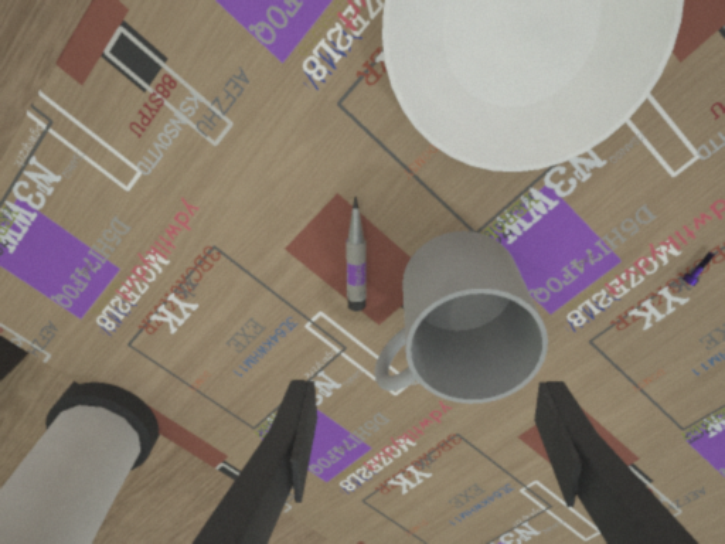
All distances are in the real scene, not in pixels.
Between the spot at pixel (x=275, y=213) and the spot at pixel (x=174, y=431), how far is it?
Straight line: 23.4 centimeters.
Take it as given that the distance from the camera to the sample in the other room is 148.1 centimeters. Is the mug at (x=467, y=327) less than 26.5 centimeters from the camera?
no
